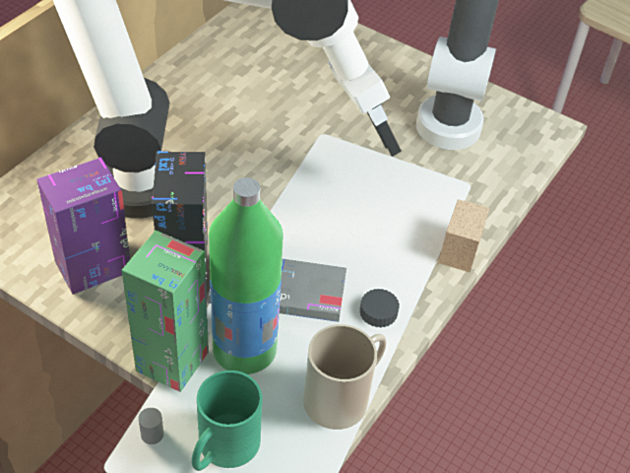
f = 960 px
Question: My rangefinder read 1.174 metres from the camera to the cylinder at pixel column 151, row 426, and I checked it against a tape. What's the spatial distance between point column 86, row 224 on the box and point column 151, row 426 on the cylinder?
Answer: About 0.283 metres.

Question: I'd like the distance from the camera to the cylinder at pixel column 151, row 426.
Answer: 1.174 metres.

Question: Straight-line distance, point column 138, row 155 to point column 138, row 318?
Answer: About 0.289 metres.

